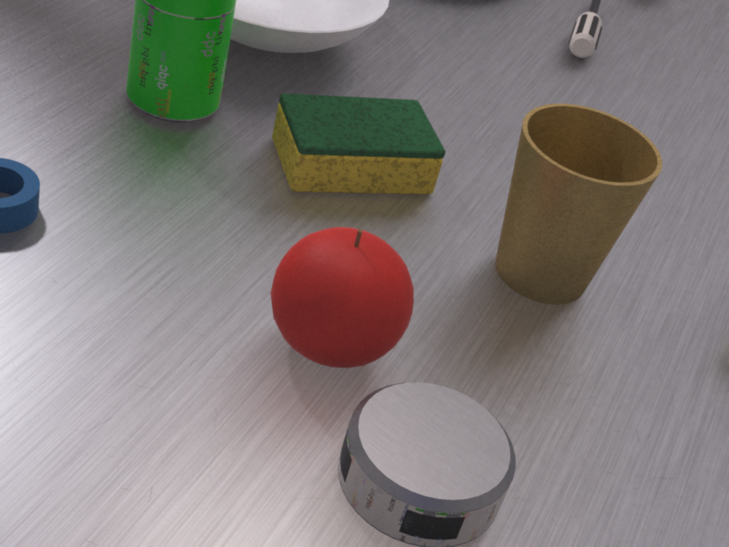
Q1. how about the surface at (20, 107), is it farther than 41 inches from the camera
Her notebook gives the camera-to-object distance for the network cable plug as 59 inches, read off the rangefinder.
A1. Nope

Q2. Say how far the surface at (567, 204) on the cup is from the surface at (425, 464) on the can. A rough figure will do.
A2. 8 inches

